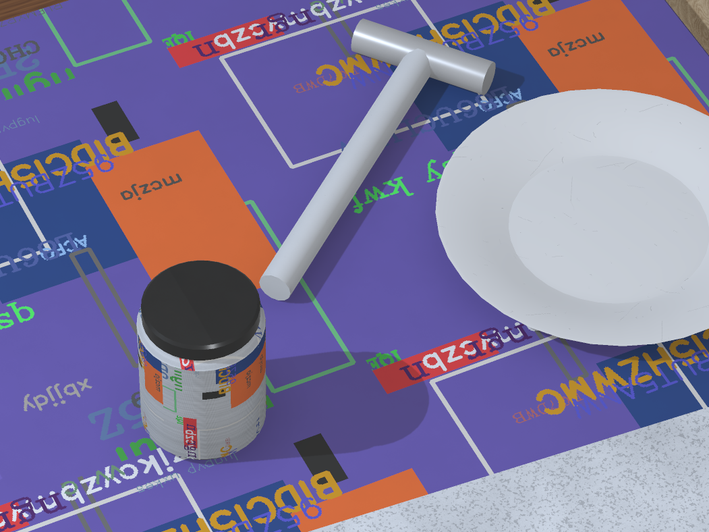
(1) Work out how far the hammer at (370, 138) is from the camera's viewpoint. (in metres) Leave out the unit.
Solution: 2.45
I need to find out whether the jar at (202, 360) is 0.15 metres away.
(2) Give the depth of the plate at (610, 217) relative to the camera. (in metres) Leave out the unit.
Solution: 2.43
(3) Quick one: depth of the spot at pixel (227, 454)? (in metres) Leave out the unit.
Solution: 2.27
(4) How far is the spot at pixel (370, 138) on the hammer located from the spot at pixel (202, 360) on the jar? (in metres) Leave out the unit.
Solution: 0.32
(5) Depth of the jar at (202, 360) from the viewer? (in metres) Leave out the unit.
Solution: 2.19
